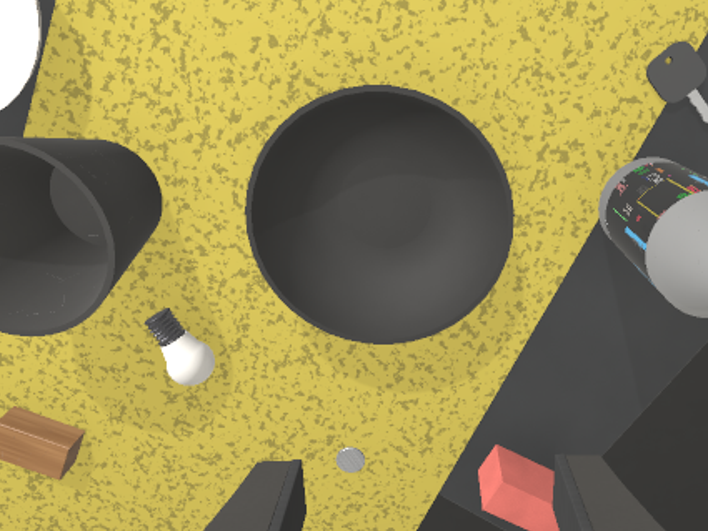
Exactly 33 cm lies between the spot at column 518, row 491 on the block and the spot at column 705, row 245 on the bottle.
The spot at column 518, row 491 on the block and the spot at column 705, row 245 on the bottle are 33 cm apart.
